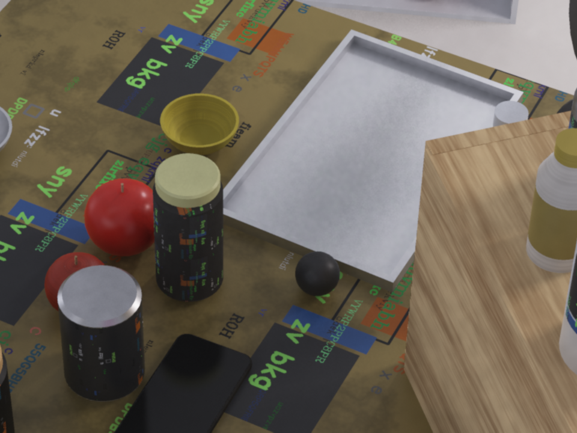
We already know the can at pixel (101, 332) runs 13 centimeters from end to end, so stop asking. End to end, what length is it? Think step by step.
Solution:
Actual span ≈ 13.0 cm (as stated)
Answer: 13.0 cm
